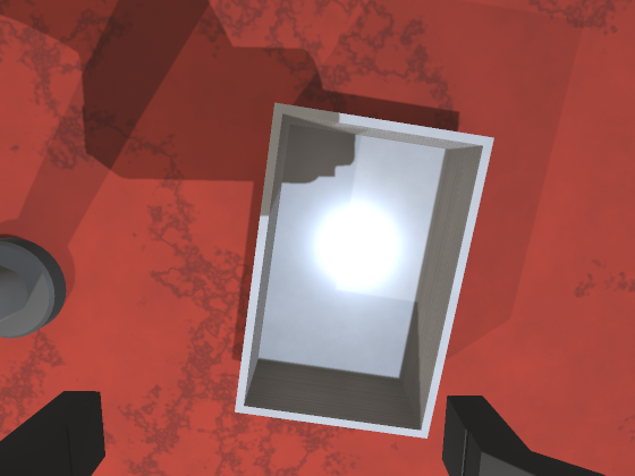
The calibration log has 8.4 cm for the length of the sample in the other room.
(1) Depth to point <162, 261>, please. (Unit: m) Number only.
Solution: 0.382
